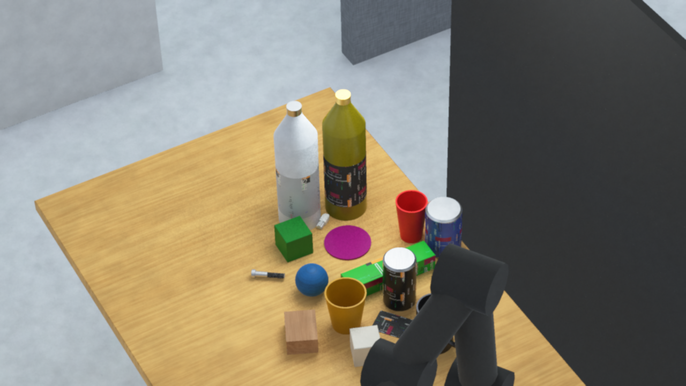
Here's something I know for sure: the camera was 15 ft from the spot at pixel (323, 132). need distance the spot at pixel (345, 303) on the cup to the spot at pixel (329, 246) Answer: 0.7 ft
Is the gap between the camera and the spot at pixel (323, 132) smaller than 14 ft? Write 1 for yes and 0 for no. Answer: 0
